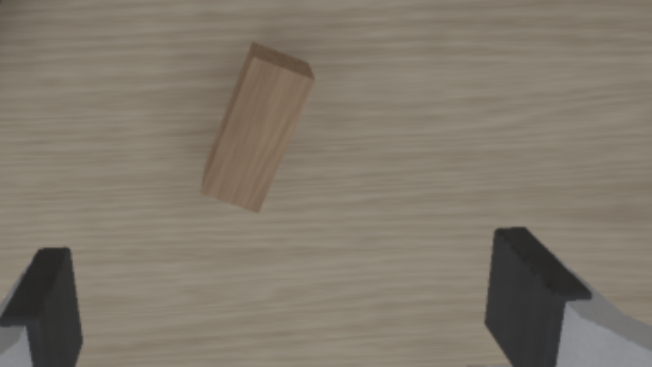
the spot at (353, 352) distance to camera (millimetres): 272
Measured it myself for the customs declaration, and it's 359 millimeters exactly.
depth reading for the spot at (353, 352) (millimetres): 359
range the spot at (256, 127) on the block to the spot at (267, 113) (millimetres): 7
